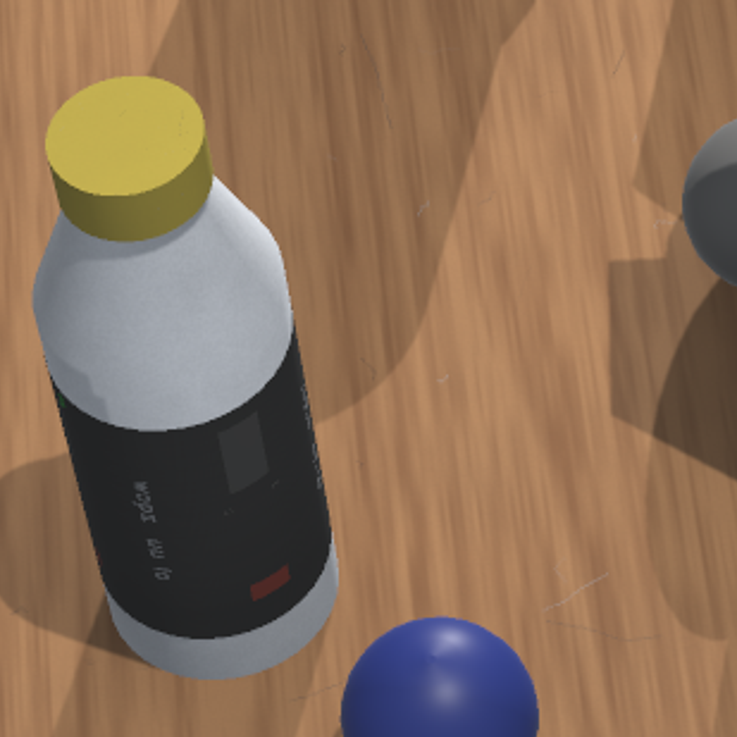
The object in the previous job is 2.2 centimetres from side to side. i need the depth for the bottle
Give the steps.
Actual span ≈ 4.8 cm
Endpoints: (57, 407), (295, 348)
Apparent span = sqrt((295 - 57)^2 + (407 - 348)^2) = 245 px
Focal length ≈ 4240 px
Depth = focal length * actual span / apparent span = 4240 * 4.8 / 245 = 83.1 cm
